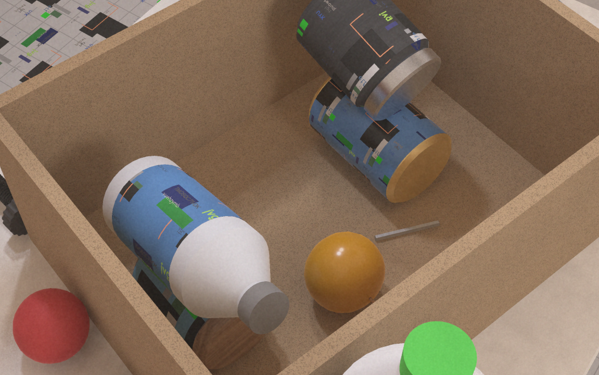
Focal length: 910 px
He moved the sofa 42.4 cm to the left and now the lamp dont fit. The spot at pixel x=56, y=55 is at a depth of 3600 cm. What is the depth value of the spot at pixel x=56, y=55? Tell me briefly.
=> I think there's been a mix-up: it looks like 197 cm, not 3600 cm.
